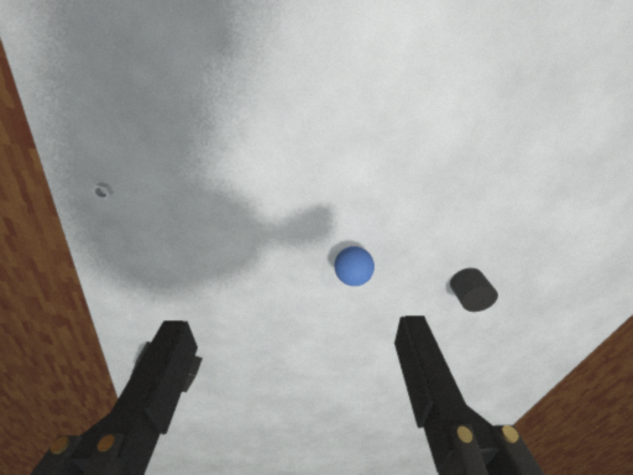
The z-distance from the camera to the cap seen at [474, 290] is 292 millimeters.
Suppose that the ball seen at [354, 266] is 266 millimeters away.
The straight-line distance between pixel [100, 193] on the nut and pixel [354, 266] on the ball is 238 millimeters.
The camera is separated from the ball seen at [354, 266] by 266 millimeters.
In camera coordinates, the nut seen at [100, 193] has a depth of 257 millimeters.
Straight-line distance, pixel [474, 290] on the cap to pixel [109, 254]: 375 millimeters.
